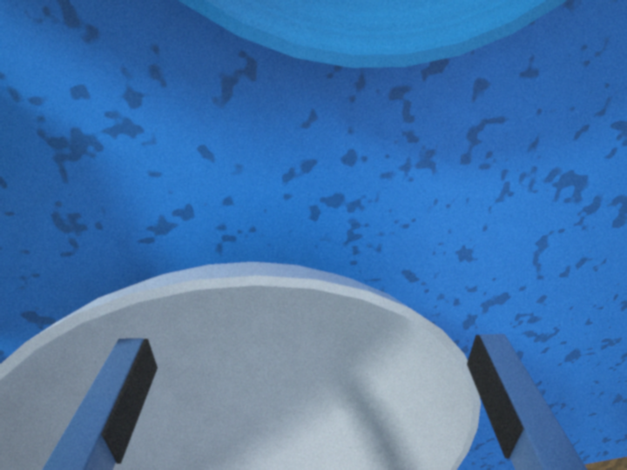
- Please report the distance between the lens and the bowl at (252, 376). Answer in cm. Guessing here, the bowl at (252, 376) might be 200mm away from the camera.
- 18 cm
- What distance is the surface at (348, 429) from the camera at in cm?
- 19.4 cm
